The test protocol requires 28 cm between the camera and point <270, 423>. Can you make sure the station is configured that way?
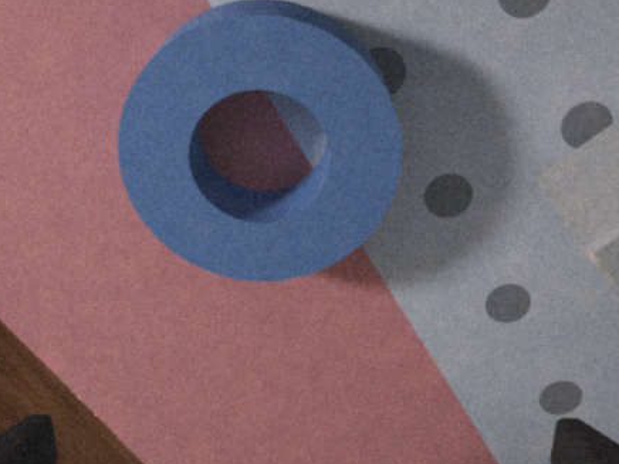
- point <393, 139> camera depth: 17 cm.
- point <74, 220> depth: 20 cm.
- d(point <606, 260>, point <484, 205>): 4.4 cm.
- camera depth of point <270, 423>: 23.1 cm.
